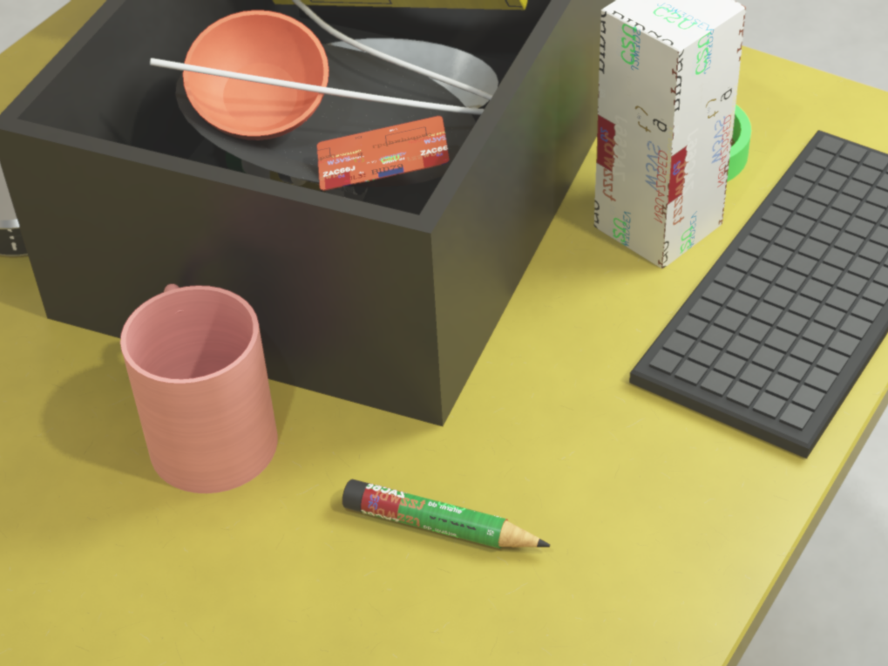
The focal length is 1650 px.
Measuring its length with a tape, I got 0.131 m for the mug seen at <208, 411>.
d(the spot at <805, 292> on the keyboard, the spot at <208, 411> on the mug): 0.422 m
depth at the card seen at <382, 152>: 1.089 m
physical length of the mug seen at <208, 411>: 0.131 m
